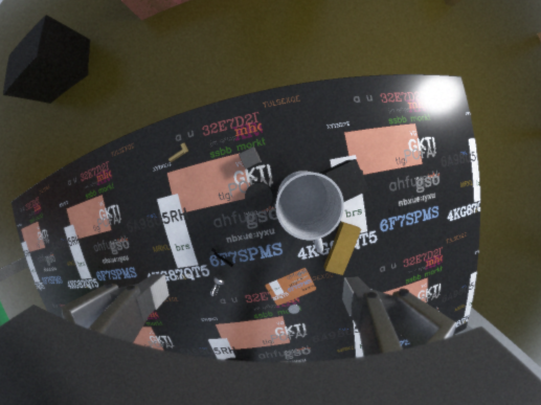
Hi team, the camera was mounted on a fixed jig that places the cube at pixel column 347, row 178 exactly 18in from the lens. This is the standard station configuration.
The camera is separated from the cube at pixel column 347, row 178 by 18in.
